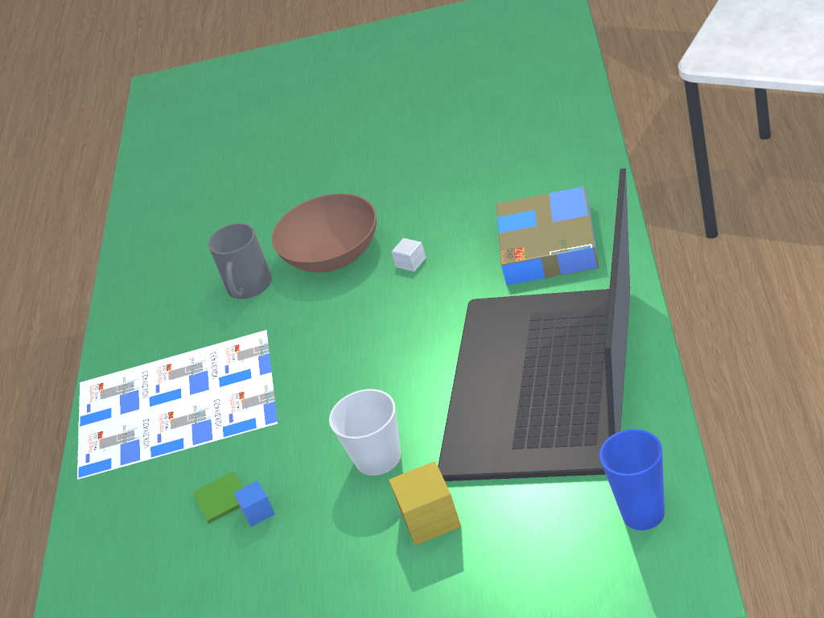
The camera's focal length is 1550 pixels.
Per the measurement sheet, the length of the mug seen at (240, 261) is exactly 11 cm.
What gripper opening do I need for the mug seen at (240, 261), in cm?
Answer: 7 cm.
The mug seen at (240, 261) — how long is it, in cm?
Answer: 11 cm.
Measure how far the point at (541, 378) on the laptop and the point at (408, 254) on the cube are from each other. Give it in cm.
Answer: 32 cm.
